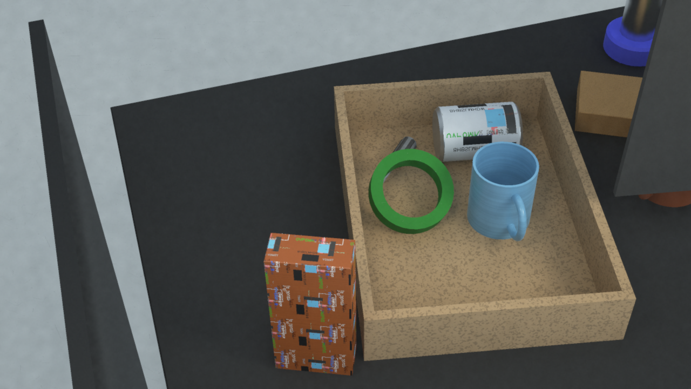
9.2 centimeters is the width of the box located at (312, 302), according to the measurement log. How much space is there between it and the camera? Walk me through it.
Physical size ≈ 9.2 cm (given)
Edge pixels: (268, 304), (355, 304)
Size in the image = 355 − 268 = 87 px
Focal length ≈ 980 px
Distance from the camera = focal length × physical size / size in the image = 980 × 9.2 / 87 = 103.6 cm
